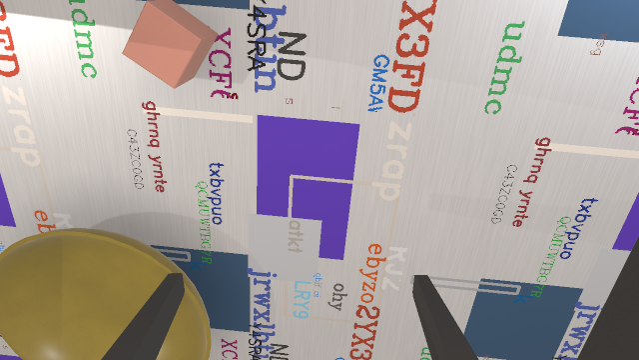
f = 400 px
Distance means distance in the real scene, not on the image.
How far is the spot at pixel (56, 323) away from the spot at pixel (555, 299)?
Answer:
Somewhere around 385 mm.
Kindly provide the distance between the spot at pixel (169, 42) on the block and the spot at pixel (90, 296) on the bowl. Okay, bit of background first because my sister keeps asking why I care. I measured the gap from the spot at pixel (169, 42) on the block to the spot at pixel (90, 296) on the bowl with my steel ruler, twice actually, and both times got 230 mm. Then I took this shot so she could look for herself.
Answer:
No need to estimate: it's 230 mm.
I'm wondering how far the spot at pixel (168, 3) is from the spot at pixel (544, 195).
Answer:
259 mm
